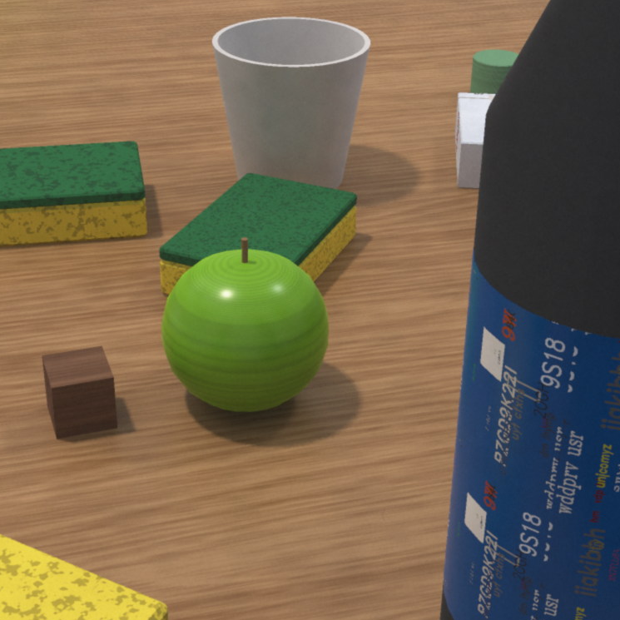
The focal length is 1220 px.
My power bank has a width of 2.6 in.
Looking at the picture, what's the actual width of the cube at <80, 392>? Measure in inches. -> Probably around 1 in.
